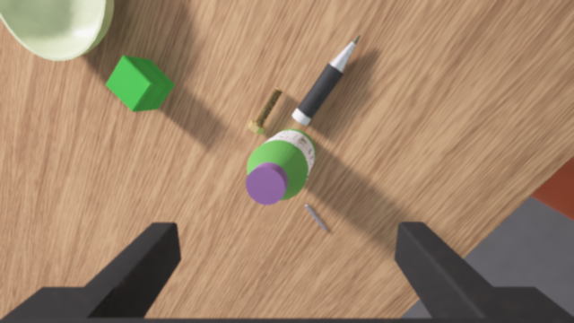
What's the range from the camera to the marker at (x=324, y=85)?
24.5 centimetres
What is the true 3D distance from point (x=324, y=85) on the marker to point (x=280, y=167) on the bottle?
10.3 centimetres
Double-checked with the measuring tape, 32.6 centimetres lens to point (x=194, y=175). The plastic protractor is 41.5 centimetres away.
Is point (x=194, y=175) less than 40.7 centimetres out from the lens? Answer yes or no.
Yes
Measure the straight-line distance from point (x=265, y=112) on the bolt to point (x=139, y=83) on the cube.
13.3 centimetres
